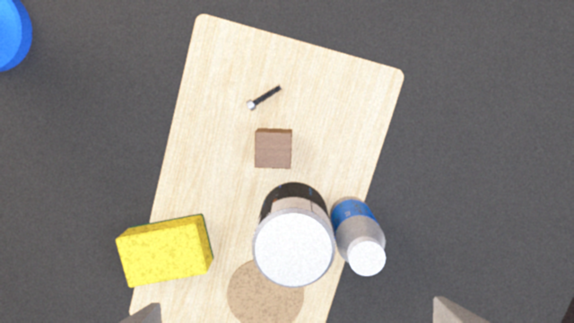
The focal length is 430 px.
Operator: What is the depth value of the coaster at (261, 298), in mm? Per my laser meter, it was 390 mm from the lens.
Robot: 390 mm
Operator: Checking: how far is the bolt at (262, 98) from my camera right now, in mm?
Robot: 354 mm
